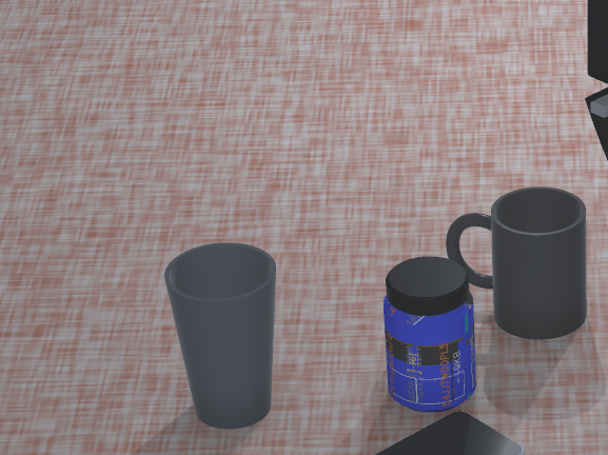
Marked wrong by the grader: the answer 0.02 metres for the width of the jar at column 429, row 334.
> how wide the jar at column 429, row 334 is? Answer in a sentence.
For the jar at column 429, row 334, the width is 0.06 metres.
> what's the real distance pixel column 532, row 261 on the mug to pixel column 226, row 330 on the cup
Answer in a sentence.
A straight line from pixel column 532, row 261 on the mug to pixel column 226, row 330 on the cup would be 0.23 metres long.
